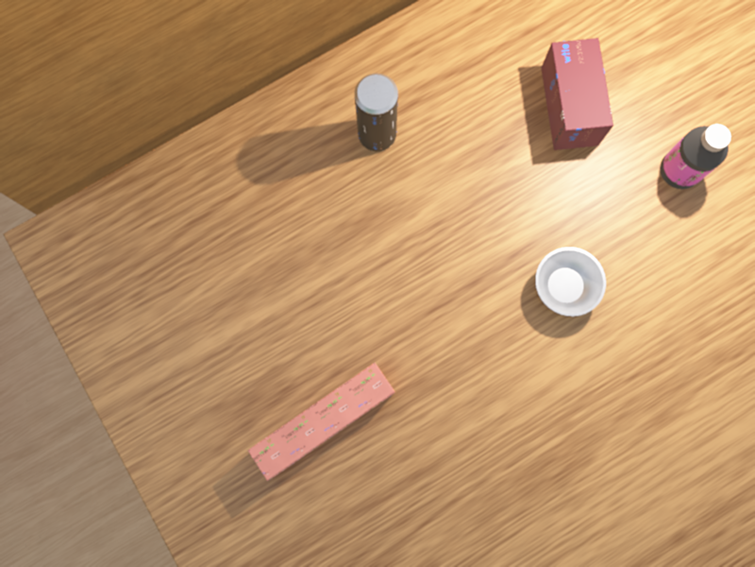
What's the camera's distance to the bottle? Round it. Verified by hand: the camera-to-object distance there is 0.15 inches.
0.15 inches can't be right. It looks like about 37 inches.
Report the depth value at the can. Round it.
about 36 inches
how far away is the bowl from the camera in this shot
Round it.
about 40 inches
